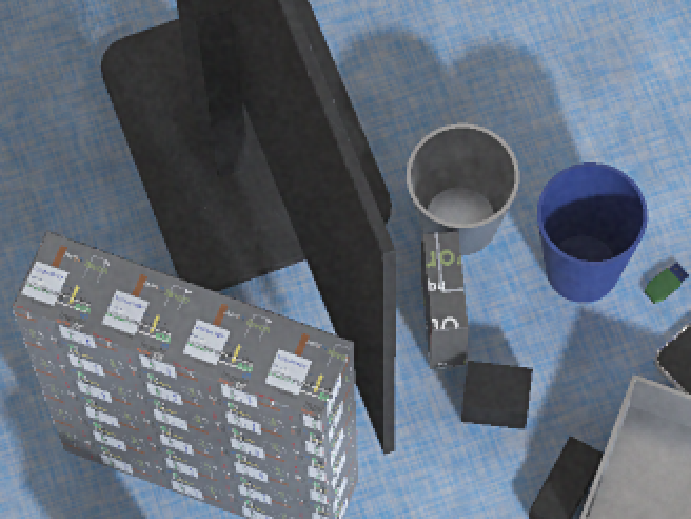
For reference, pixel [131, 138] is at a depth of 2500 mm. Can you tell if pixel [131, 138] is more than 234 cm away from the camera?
yes
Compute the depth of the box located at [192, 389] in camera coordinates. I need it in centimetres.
209 cm.
